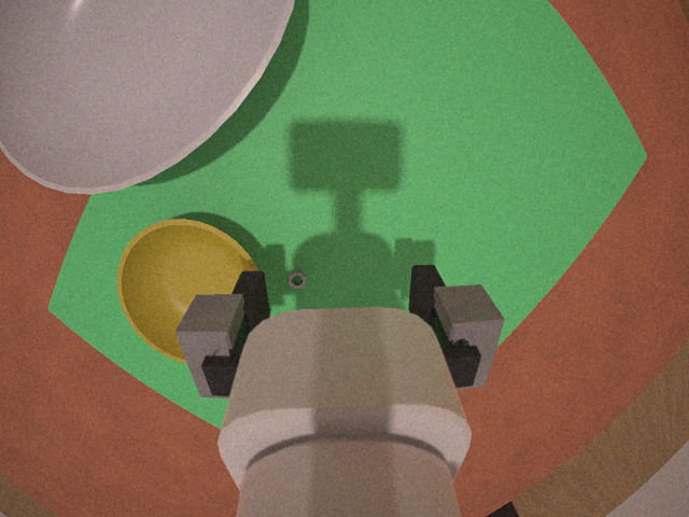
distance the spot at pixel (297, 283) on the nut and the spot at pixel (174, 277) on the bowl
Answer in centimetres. Close to 7.7 cm.
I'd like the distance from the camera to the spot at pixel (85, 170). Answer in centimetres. 14 cm.
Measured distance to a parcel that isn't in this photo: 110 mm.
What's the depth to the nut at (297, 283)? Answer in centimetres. Estimated at 20.8 cm.
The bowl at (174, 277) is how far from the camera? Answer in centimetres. Roughly 19.7 cm from the viewpoint.
